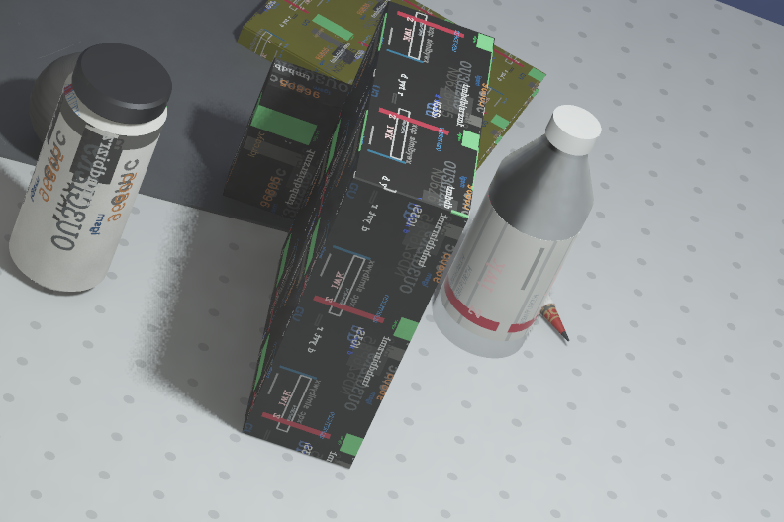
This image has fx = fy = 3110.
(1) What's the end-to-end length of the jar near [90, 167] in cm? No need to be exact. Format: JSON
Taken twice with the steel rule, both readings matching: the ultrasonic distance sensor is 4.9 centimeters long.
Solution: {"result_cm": 15}
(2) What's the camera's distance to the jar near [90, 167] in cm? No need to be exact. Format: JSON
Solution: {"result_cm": 174}
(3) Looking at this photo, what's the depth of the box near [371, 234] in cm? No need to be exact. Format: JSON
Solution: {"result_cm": 167}
